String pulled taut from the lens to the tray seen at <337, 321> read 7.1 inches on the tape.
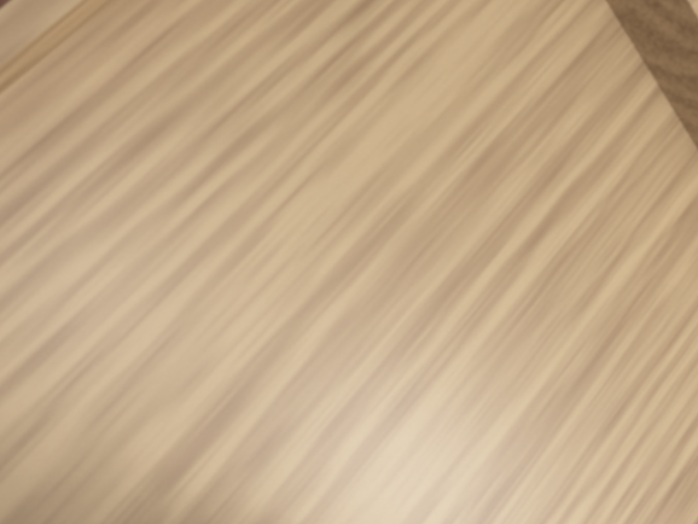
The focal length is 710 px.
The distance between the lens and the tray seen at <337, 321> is 7.1 inches.
